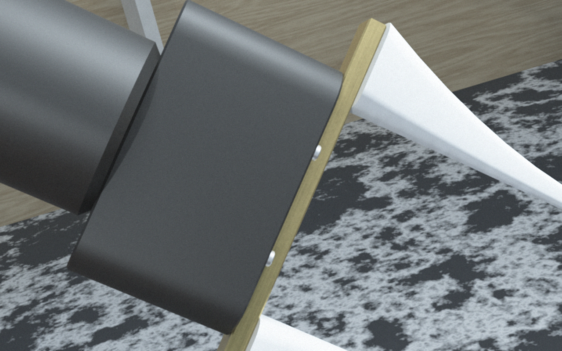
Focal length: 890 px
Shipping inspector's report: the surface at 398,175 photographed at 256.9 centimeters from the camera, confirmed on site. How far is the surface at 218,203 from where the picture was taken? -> 23 centimeters
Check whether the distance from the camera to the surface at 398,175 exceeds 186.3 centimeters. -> yes
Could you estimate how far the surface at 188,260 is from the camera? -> 22.9 centimeters
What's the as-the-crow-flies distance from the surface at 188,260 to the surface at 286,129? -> 4.3 centimeters
